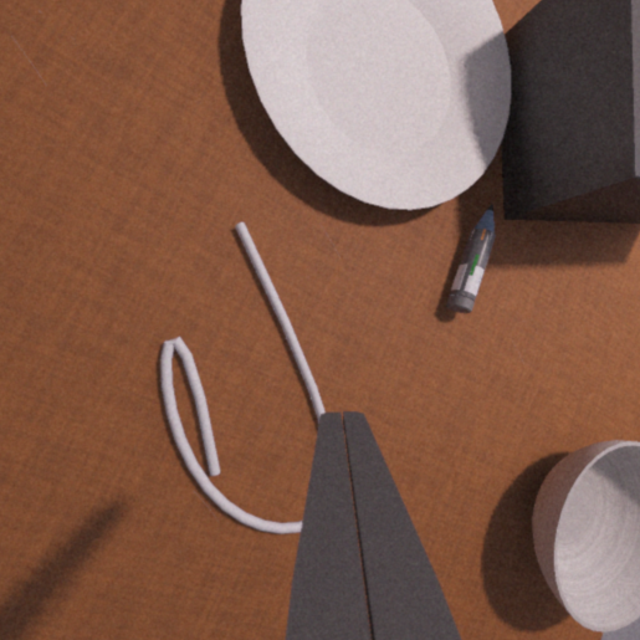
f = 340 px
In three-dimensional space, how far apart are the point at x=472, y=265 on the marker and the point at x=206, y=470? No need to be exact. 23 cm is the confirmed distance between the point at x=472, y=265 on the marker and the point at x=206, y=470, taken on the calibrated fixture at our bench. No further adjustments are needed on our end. 23 cm.
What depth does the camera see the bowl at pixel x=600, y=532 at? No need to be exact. 32 cm.
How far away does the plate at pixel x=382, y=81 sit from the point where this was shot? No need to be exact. 24 cm.
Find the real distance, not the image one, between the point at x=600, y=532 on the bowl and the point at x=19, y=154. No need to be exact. 52 cm.
